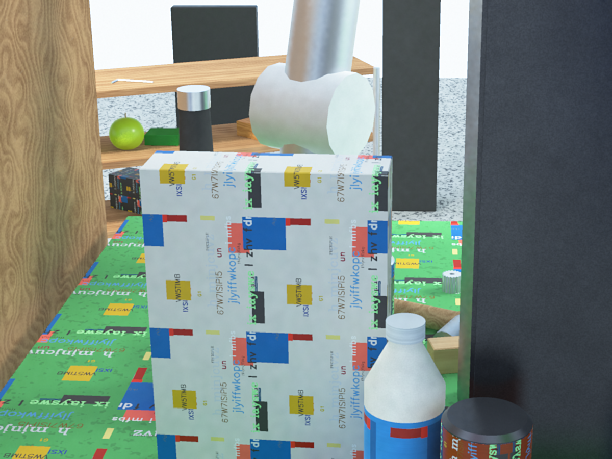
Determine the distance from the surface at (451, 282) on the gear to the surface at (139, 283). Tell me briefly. Around 375 mm.
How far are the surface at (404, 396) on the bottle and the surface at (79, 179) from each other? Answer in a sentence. That's roughly 794 mm.
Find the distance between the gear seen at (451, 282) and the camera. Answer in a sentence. It's roughly 1389 mm from the lens.
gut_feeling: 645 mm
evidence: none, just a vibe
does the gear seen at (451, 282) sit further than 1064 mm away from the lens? yes
